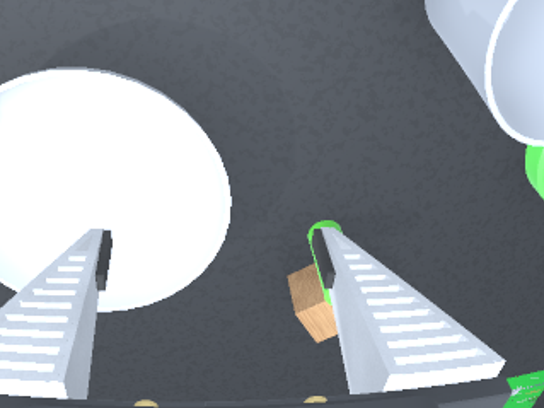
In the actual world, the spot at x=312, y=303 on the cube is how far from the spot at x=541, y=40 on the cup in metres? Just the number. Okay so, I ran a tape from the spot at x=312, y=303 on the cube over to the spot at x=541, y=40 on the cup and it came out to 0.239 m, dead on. 0.239
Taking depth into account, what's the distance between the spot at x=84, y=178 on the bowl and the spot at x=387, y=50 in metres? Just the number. 0.214
